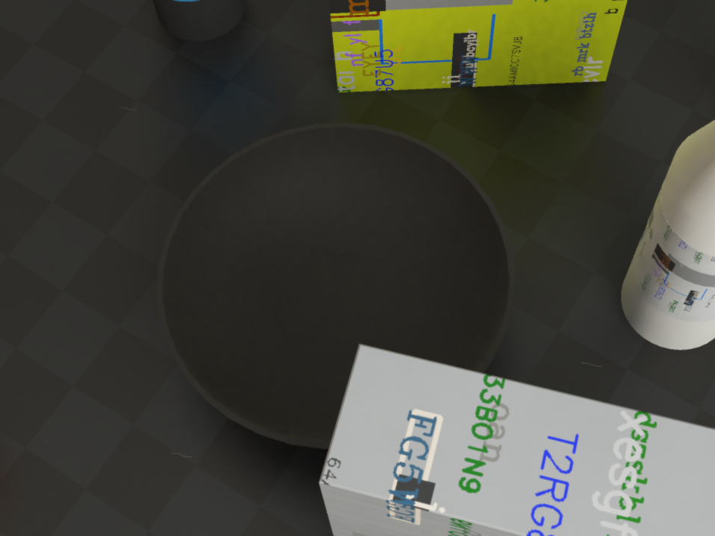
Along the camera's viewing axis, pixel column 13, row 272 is 68cm out.
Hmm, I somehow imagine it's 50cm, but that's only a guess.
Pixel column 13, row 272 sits 68cm from the camera.
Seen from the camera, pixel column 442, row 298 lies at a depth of 65cm.
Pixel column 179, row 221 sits 62cm from the camera.
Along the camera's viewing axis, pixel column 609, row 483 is 40cm out.
